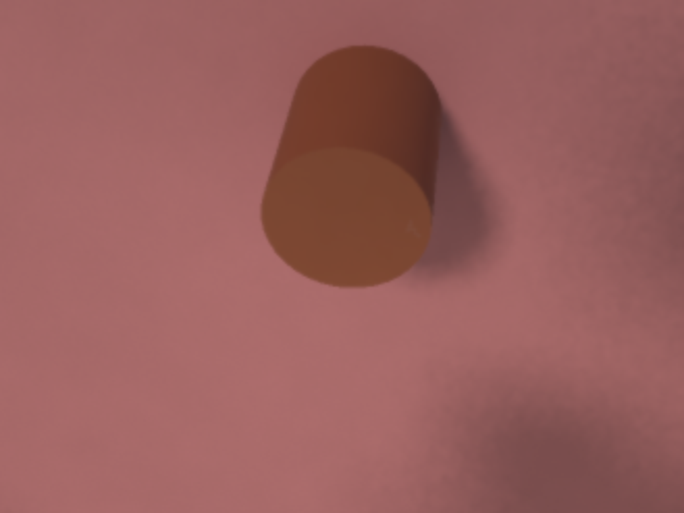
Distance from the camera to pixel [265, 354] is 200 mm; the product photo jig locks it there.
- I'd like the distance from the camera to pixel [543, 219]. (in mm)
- 172 mm from the camera.
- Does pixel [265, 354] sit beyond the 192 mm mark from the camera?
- yes
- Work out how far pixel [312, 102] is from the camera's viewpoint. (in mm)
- 147 mm.
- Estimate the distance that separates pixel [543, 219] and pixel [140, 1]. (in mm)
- I get 74 mm.
